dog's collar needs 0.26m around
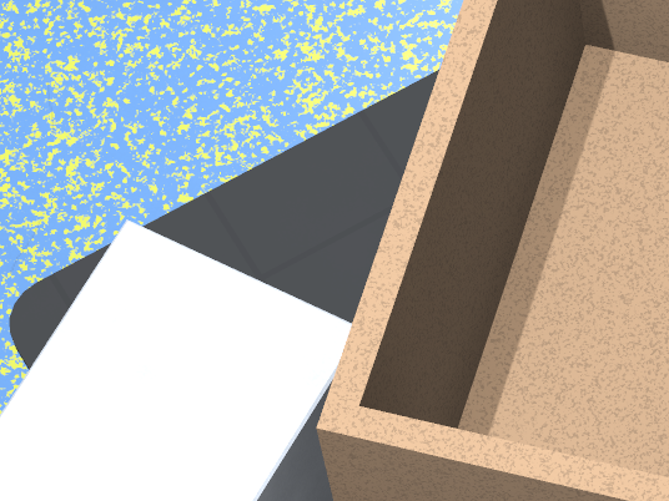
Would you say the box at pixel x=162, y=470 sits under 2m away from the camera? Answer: Yep
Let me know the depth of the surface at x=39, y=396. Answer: 1.68m
